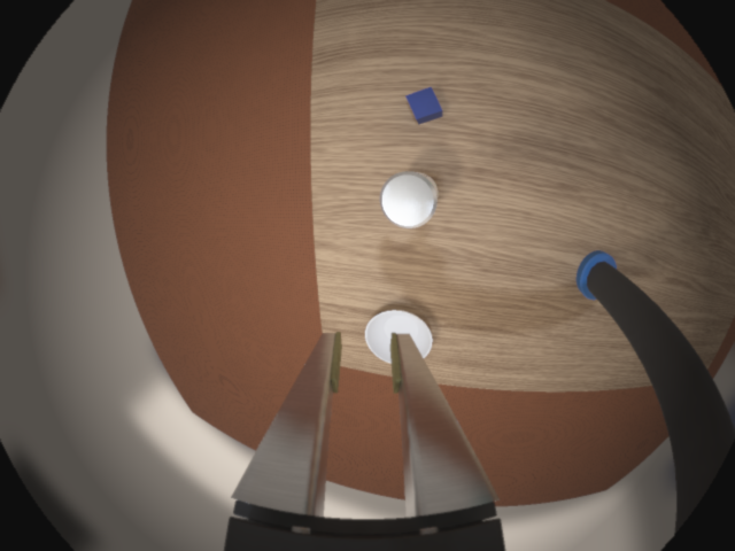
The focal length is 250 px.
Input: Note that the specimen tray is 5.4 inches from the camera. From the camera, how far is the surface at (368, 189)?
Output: 15.6 inches
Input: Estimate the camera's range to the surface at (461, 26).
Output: 9.3 inches
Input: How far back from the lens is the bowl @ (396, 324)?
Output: 18.7 inches
